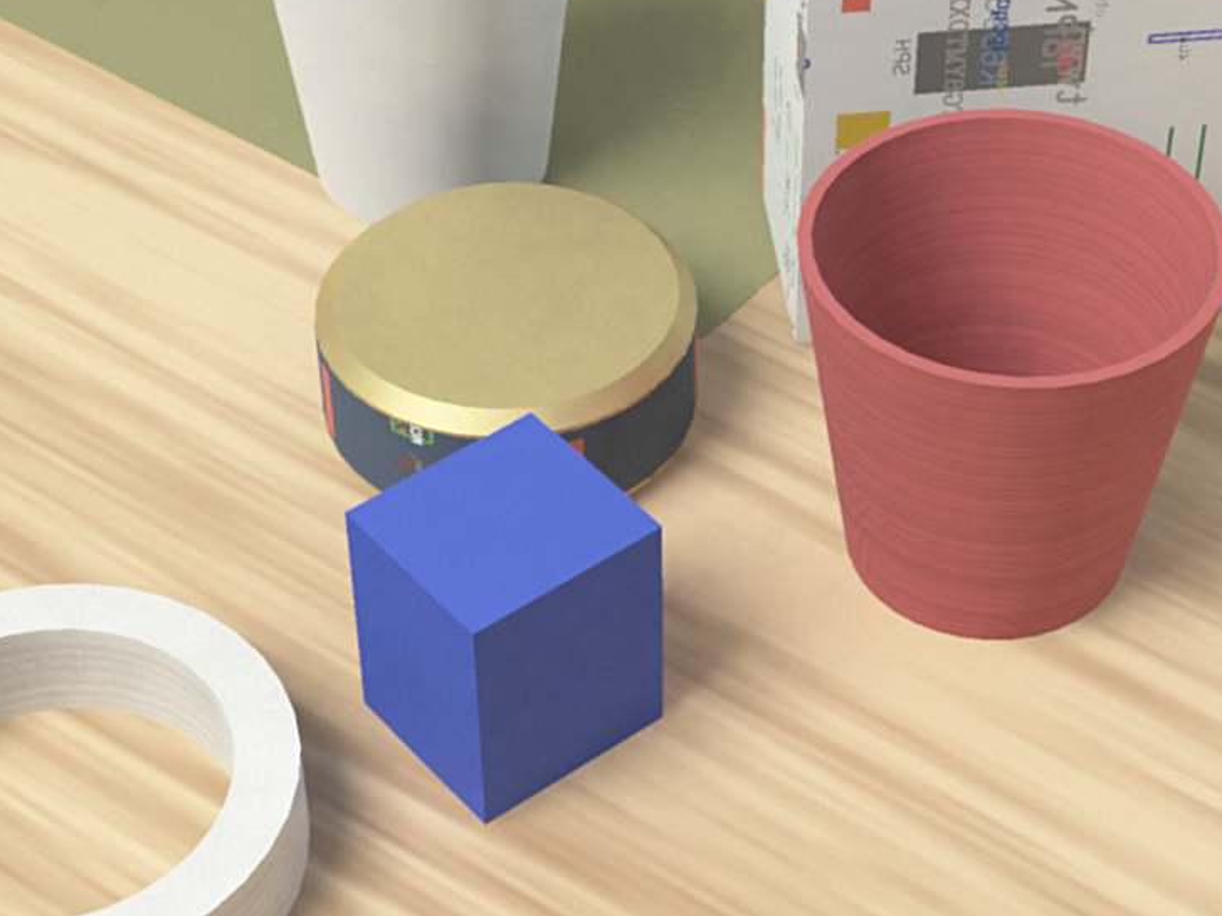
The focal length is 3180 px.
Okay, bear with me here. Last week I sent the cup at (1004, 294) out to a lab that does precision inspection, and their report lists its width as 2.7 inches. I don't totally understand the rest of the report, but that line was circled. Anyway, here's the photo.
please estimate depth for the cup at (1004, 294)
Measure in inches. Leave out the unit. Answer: 23.5
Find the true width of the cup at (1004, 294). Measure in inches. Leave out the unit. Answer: 2.7
